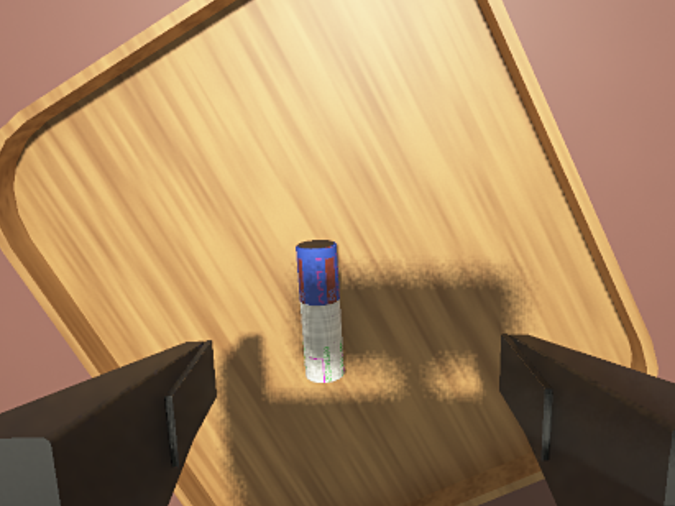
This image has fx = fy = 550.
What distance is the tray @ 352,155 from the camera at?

19.1 cm

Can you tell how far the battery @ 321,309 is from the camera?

19 cm

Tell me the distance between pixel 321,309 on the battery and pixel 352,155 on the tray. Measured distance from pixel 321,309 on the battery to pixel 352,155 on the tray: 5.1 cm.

5.1 cm

